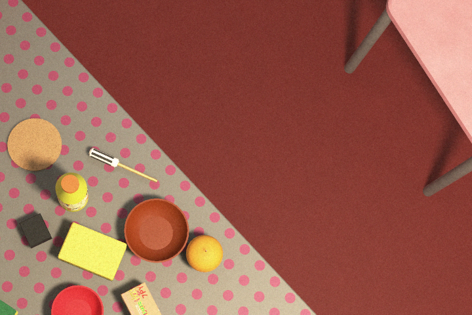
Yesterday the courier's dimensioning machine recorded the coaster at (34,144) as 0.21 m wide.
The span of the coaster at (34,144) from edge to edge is 0.21 m.
